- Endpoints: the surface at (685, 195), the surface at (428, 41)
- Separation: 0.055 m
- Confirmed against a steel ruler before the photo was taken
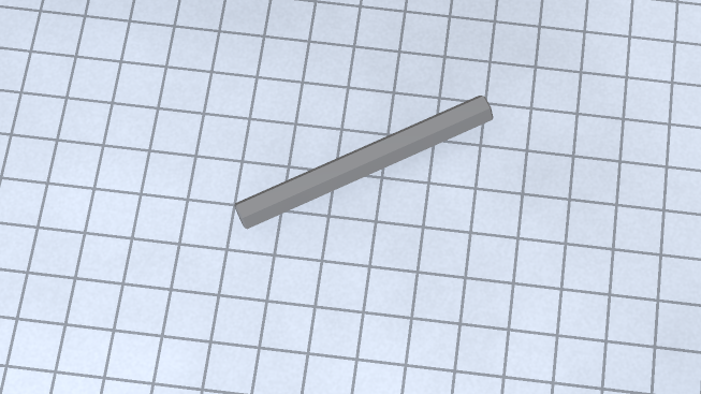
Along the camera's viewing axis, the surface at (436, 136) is 0.252 m out.
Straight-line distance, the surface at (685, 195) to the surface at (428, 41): 0.055 m.
